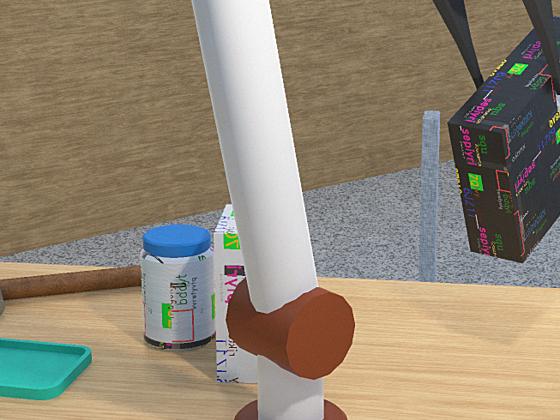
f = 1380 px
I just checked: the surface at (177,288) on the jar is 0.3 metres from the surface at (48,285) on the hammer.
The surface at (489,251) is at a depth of 1.649 metres.
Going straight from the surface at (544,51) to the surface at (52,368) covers 0.723 metres.
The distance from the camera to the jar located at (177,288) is 1.771 metres.
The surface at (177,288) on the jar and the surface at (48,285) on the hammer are 0.3 metres apart.
